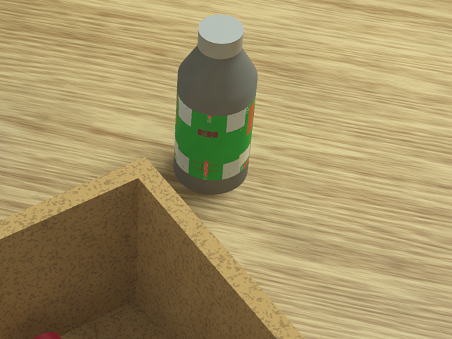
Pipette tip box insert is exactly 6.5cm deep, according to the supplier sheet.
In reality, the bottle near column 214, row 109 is 5.3cm wide.
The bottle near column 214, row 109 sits 85.6cm from the camera.
